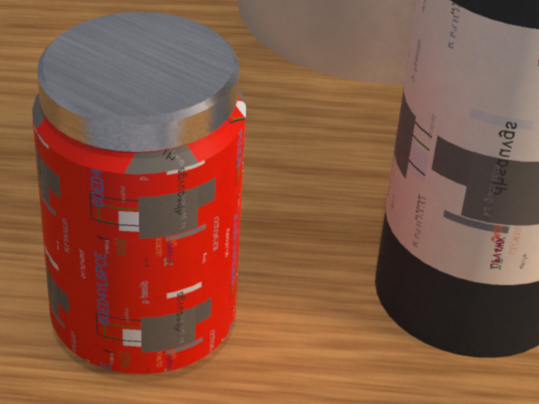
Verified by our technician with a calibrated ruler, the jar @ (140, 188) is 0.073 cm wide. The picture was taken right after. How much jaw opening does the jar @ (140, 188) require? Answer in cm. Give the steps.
0.073 cm can't be right, so I'll go by the picture.
Depth ≈ 41.1 cm
Endpoints: (39, 193), (241, 193)
Apparent size = 241 - 39 = 202 px
Focal length ≈ 1140 px
True size = depth · apparent size / focal length = 41.1 · 202 / 1140 = 7.3 cm
